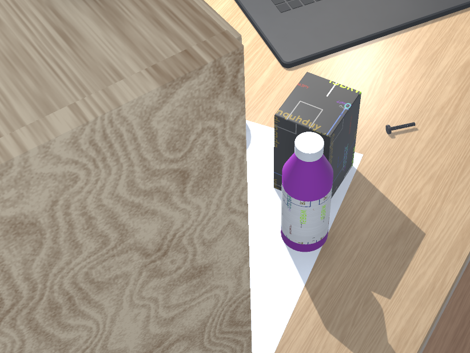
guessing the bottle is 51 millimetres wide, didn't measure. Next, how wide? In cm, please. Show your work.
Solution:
Distance ≈ 94.0 cm
Edge pixels: (282, 191), (331, 192)
Apparent size = sqrt((331 - 282)^2 + (192 - 191)^2) = 49 px
Focal length ≈ 880 px
Physical size = distance * apparent size / focal length = 94.0 * 49 / 880 = 5.2 cm
